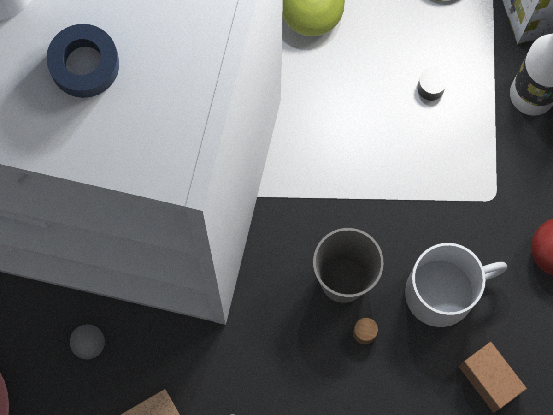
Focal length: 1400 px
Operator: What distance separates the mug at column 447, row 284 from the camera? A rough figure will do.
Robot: 175 cm
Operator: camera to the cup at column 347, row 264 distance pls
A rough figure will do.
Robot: 176 cm
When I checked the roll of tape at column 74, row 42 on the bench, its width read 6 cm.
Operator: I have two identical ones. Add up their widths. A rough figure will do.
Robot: 12 cm
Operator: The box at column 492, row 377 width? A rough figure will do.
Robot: 7 cm
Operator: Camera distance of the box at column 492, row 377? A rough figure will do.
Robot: 173 cm
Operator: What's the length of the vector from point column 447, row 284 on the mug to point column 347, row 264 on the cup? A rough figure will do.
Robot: 13 cm
